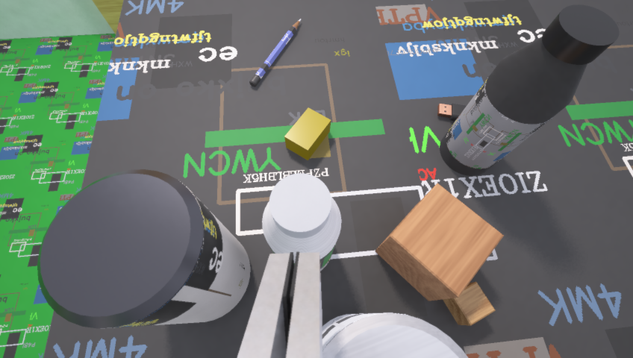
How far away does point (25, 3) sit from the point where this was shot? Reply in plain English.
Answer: About 142.4cm from the camera.
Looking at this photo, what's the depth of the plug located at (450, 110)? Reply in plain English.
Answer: I'd estimate 29.5cm.
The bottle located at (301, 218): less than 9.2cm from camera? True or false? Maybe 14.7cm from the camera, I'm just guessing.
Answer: False.
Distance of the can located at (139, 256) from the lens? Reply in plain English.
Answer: Its depth is about 12.2cm.
